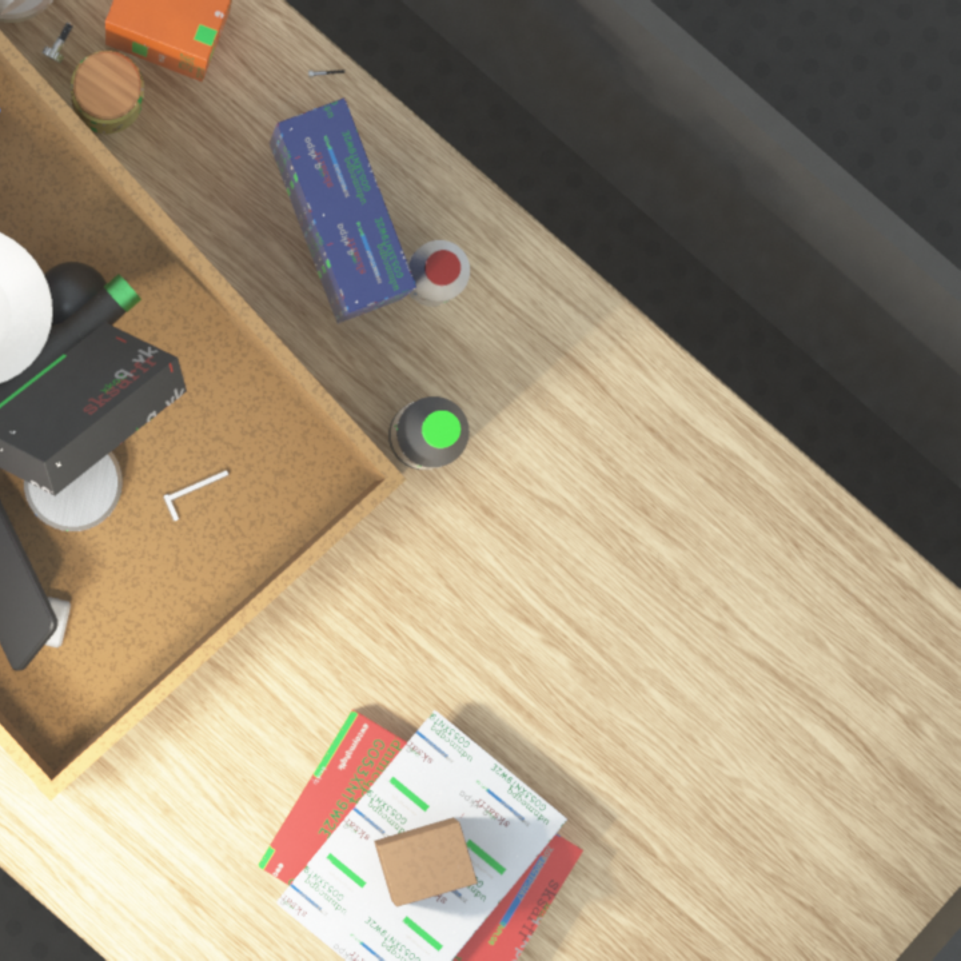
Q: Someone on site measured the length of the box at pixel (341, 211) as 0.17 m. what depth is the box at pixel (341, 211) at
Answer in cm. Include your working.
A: Real size ≈ 17.0 cm (as stated)
Edges: (304, 114), (377, 307)
Size in the image = √((377 - 304)² + (307 - 114)²) = 206 px
Focal length ≈ 4570 px
Distance from the camera = focal length · real size / size in the image = 4570 · 17.0 / 206 = 377.1 cm
